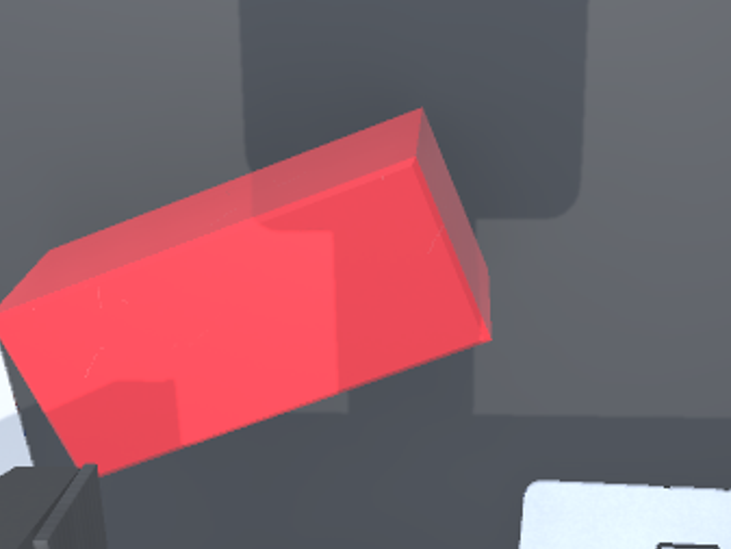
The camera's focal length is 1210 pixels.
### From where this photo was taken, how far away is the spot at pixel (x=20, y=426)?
Roughly 22 centimetres from the viewpoint.

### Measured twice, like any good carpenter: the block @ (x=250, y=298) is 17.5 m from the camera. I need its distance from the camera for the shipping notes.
Roughly 17.5 centimetres. The 17.5 m figure must have the wrong number or unit.

